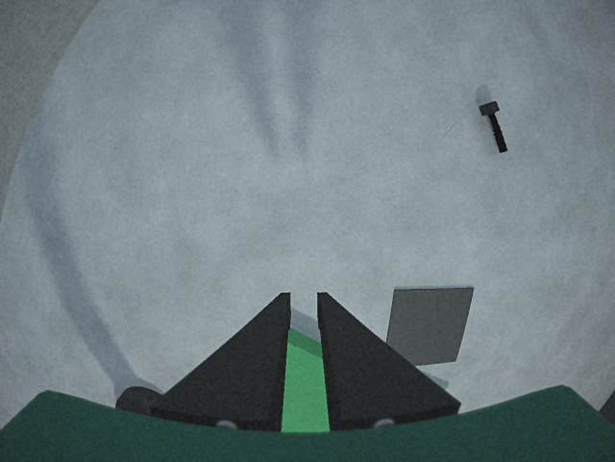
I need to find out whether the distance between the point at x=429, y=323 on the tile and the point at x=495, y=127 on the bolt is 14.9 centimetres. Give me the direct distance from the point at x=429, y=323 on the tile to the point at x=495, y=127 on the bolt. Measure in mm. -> Roughly 197 mm
